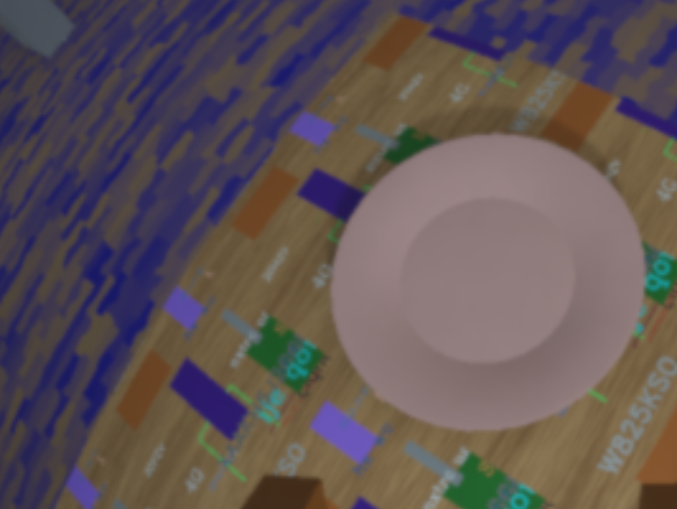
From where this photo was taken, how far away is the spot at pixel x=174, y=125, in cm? About 170.1 cm.
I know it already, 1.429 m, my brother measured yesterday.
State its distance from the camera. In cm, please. 142.9 cm.
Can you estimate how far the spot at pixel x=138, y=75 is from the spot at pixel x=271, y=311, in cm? About 145.7 cm.
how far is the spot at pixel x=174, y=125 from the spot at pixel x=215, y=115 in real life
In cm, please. About 12.1 cm.
